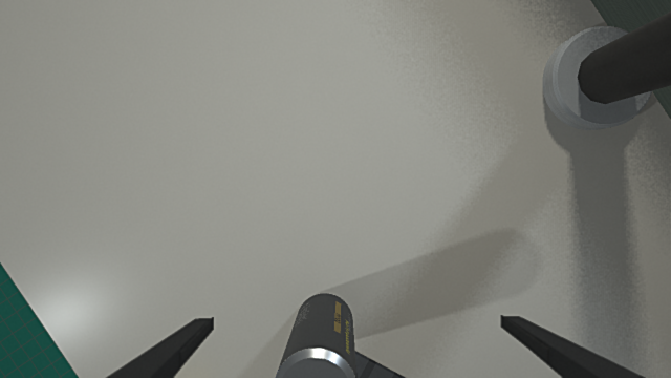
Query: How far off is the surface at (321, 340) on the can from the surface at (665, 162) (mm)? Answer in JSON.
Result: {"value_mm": 357}
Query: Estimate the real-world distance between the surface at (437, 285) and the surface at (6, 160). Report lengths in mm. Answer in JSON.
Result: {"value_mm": 429}
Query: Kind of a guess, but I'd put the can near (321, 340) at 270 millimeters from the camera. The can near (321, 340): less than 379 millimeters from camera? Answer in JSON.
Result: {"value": true}
